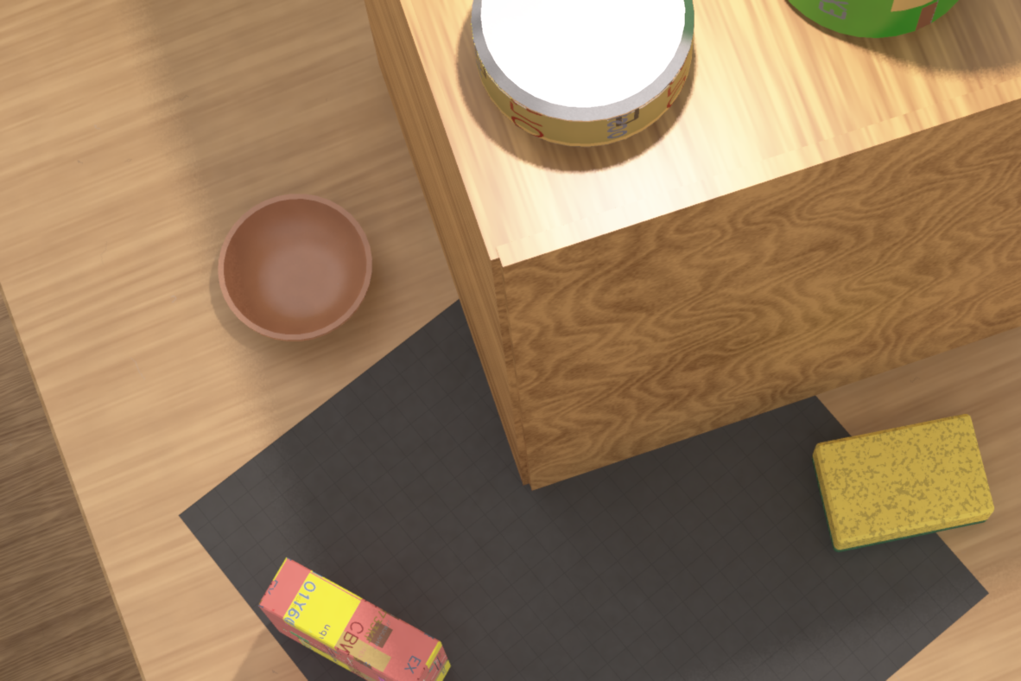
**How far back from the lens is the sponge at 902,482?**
1.222m

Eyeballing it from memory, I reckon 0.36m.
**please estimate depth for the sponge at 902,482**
1.222m

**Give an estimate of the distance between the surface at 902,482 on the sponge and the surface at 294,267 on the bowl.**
0.354m

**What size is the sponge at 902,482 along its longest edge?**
0.088m

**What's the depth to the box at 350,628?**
1.144m

